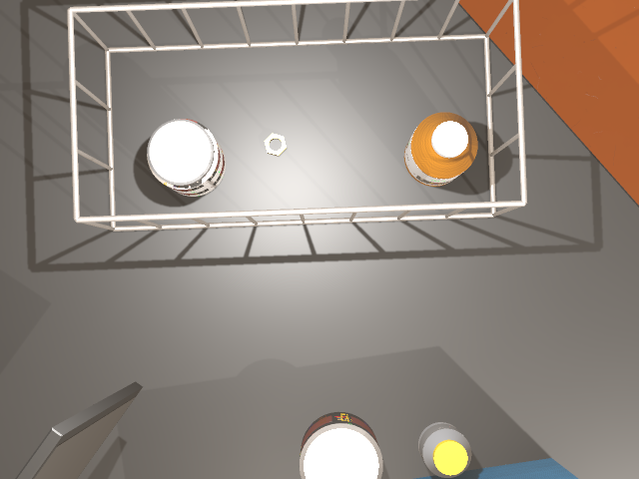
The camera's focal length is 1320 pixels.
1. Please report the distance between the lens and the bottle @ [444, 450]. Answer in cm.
117.7
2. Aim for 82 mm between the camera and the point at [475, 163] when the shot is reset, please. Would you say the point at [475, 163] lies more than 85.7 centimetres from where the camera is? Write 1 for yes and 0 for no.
1
